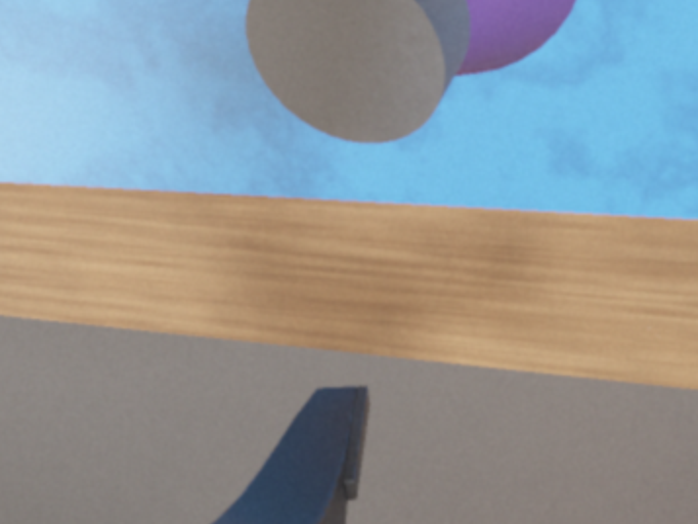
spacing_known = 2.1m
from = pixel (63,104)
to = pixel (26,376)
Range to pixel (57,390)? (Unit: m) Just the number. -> 2.444
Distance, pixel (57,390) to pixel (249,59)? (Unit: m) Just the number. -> 2.163
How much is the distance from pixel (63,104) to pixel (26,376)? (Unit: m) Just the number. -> 2.1
